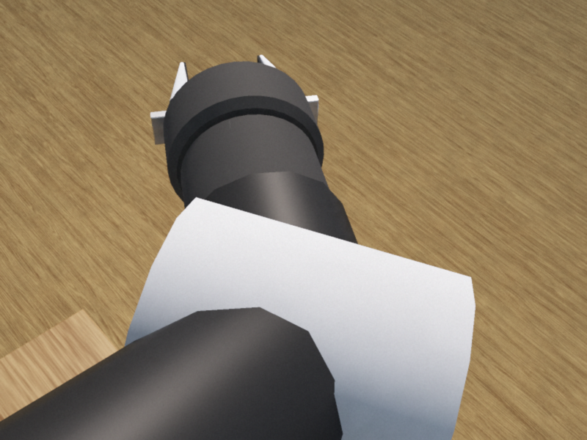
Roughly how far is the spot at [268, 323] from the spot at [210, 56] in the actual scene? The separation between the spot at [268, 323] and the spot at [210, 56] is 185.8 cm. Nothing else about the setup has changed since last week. 185.8 cm
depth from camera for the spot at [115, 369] approx. 15.5 cm
